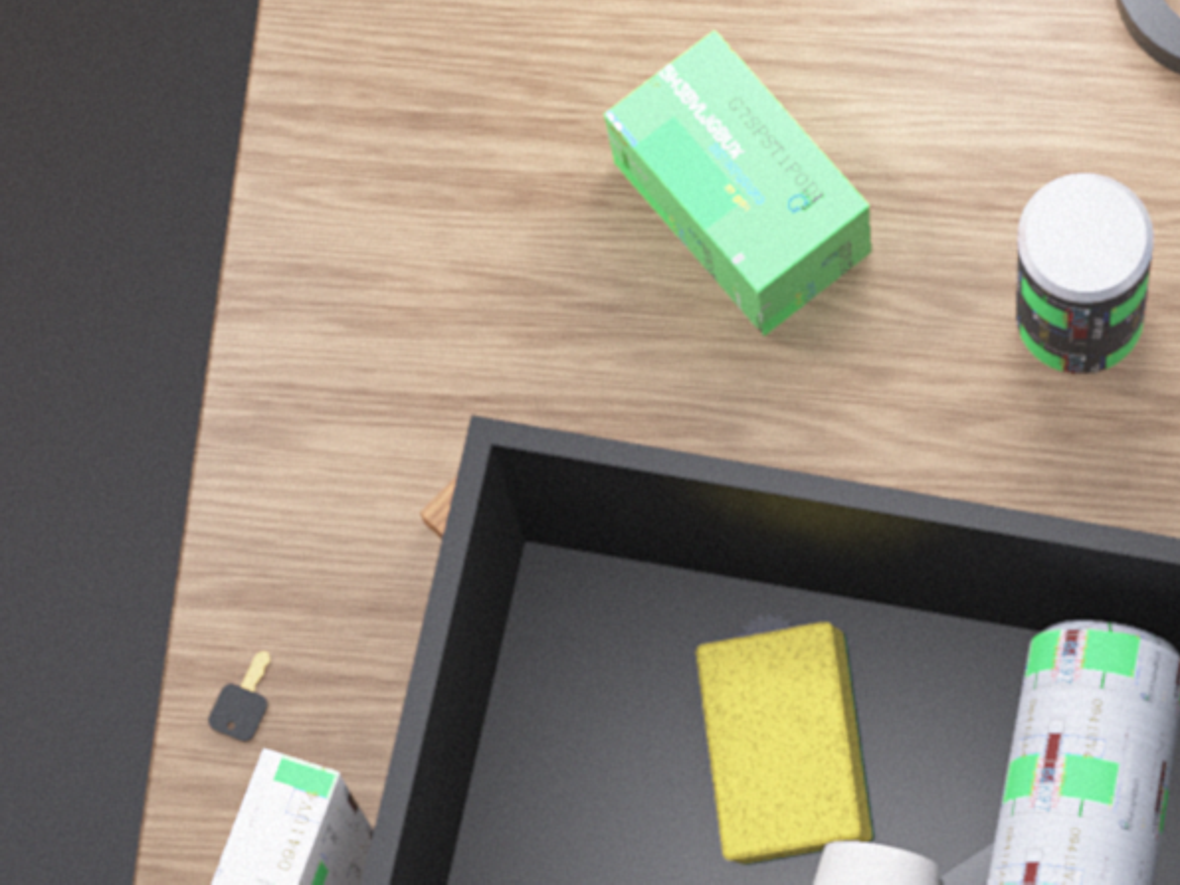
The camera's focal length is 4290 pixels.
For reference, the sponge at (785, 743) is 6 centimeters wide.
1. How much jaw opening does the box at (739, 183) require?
7 centimeters wide.
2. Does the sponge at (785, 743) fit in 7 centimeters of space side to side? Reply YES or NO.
YES
